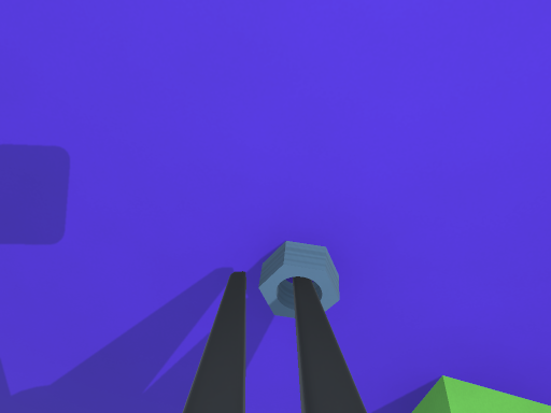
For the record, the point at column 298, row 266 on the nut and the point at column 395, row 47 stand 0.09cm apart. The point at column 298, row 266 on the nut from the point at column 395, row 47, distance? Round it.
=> I think there's been a mix-up: it looks like 6cm, not 0.09cm.
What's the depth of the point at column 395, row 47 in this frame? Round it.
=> 11cm.
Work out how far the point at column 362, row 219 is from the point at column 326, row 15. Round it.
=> 5cm.
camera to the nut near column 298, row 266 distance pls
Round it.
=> 13cm.
